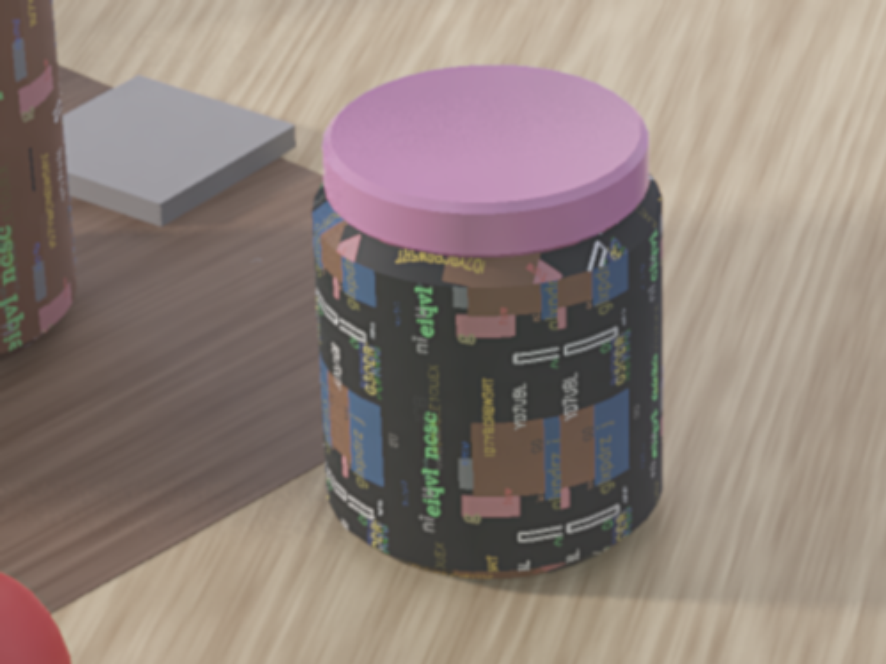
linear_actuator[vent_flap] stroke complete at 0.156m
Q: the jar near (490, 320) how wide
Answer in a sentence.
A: Width-wise, the jar near (490, 320) comes in at 0.085m.
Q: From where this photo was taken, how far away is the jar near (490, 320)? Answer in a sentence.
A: The camera sees the jar near (490, 320) at a depth of 0.966m.
